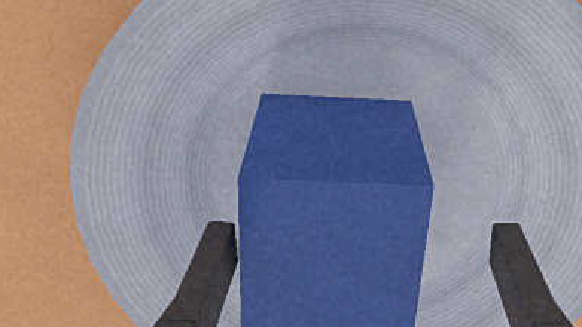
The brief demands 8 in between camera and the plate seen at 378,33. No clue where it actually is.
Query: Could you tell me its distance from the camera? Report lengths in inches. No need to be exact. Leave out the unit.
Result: 6
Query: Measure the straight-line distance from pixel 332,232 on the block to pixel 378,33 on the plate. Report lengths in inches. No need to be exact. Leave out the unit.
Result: 2
